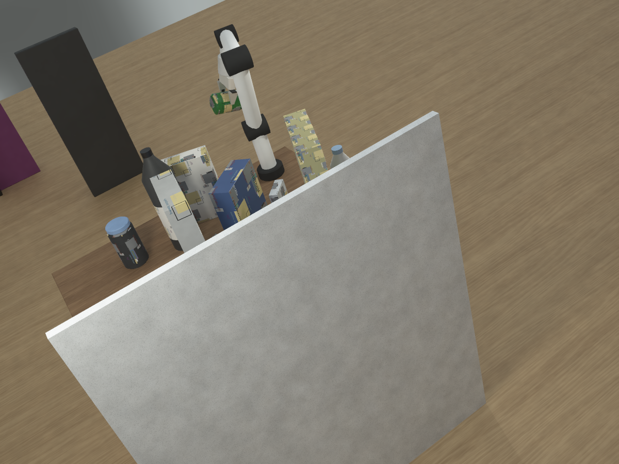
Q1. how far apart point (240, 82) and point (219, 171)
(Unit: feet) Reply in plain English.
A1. Taking depth into account, point (240, 82) and point (219, 171) are 5.8 feet apart.

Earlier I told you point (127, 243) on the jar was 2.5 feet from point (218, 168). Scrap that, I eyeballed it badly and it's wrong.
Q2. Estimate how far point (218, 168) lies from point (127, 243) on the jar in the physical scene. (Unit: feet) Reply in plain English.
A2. Measured in 3D, the distance from point (127, 243) on the jar to point (218, 168) is 5.9 feet.

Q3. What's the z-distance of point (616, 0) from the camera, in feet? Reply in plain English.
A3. Point (616, 0) is at a depth of 12.8 feet.

